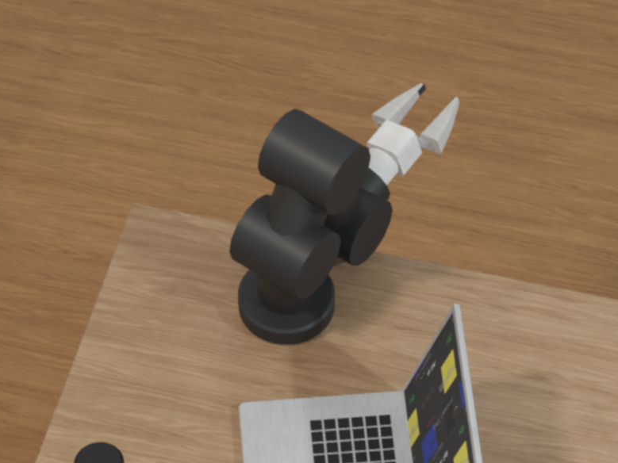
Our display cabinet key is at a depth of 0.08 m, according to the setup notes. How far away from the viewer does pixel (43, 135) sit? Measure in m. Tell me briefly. It's about 4.68 m away.
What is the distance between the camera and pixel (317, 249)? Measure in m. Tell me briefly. That's 3.53 m.
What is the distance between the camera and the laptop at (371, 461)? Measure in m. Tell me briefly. Estimated at 3.52 m.
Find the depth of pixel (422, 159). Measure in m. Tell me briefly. Roughly 4.64 m.
